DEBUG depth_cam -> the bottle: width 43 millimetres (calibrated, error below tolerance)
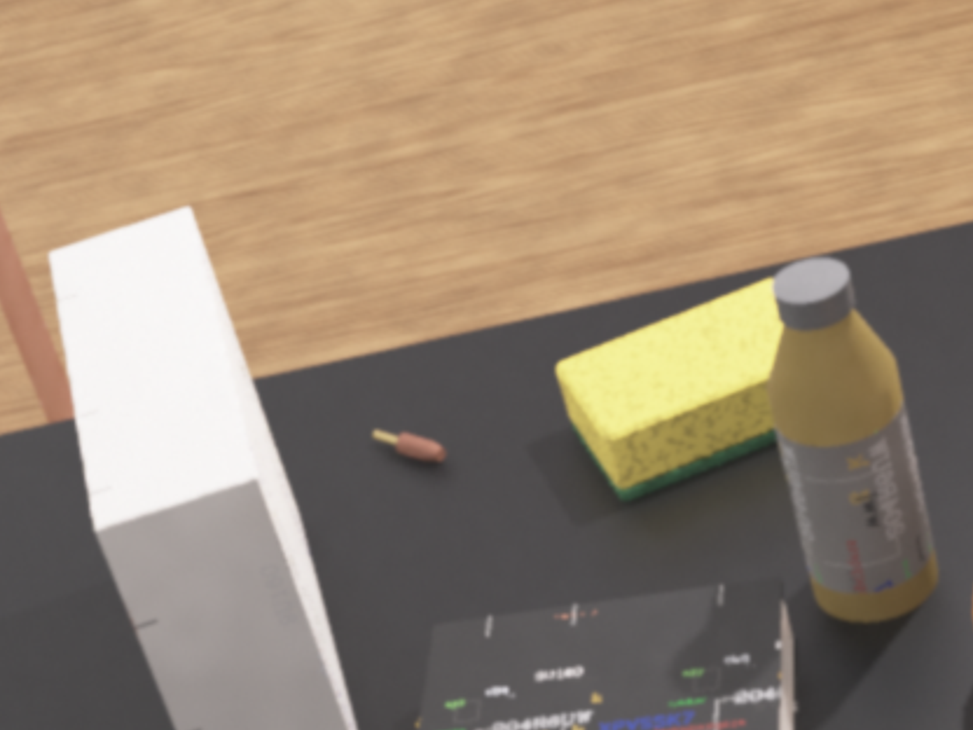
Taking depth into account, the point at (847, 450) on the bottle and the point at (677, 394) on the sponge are 142 millimetres apart.
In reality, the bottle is 43 millimetres wide.
